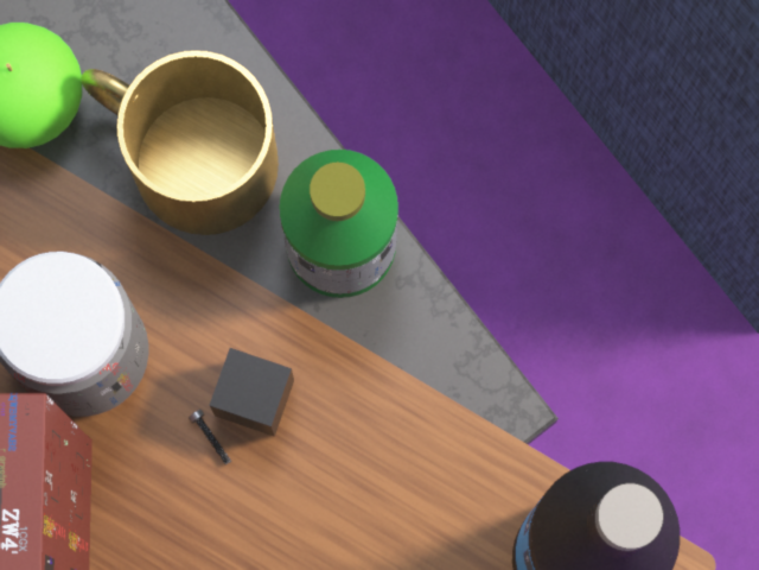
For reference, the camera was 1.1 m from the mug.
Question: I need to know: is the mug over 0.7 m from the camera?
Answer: yes

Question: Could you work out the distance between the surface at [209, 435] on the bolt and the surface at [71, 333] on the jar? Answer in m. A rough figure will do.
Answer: approximately 0.1 m

